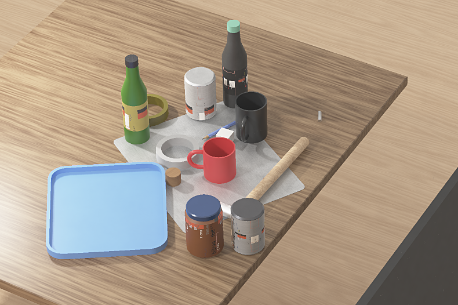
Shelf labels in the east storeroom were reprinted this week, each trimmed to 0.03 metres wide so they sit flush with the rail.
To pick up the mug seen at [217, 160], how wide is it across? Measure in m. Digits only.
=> 0.11
